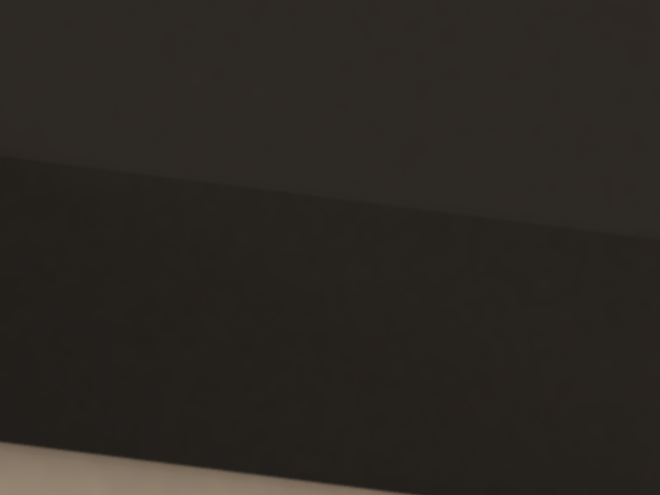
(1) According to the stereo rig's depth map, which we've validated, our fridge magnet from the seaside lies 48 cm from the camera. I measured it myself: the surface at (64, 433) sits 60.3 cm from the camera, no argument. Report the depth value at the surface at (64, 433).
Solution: 60.3 cm
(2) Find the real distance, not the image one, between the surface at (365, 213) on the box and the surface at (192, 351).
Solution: roughly 4.3 cm
